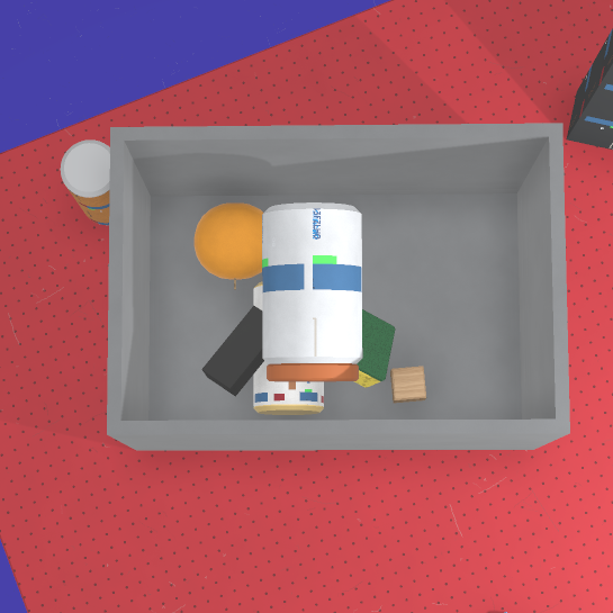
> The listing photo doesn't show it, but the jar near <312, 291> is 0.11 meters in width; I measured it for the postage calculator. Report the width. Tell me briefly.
The jar near <312, 291> measures 0.11 meters across.
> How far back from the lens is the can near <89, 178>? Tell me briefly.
The depth of the can near <89, 178> is 1.86 meters.
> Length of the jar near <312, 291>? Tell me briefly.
The span of the jar near <312, 291> along its longest direction is 0.19 meters.
